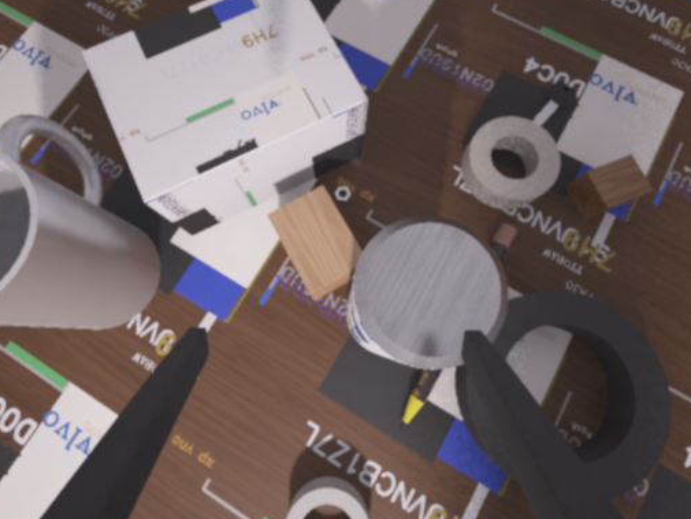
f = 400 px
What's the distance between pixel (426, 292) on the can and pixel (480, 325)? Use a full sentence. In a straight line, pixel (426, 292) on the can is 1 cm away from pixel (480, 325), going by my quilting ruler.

The vector from pixel (426, 292) on the can to pixel (480, 325) has a length of 1 cm.

